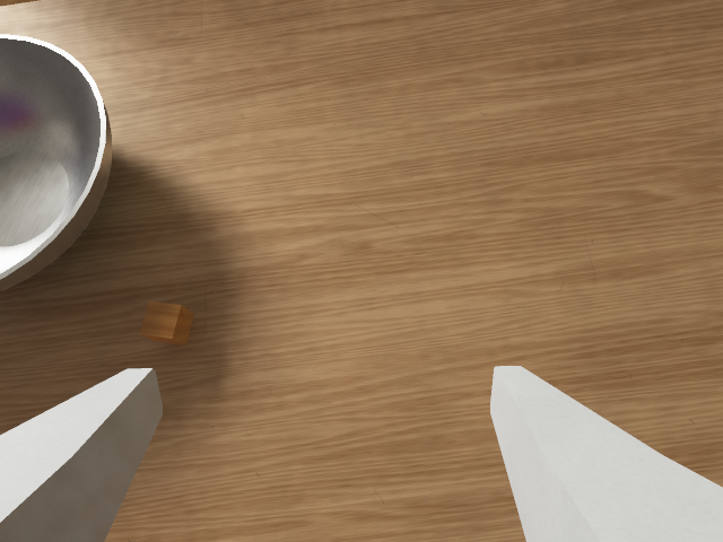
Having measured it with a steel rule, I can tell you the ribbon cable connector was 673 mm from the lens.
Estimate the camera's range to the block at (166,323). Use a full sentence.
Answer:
The block at (166,323) sits 273 mm from the camera.
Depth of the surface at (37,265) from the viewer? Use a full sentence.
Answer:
The distance from the camera to the surface at (37,265) is 264 mm.
